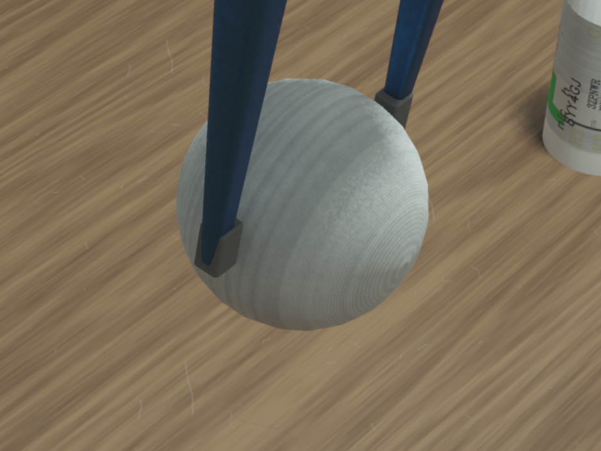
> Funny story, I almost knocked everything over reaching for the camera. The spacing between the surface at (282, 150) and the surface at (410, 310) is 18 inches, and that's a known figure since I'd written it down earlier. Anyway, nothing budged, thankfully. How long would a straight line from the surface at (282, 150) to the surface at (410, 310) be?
18 inches
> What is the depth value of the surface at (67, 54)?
42.4 inches
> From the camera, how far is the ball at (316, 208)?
18.9 inches
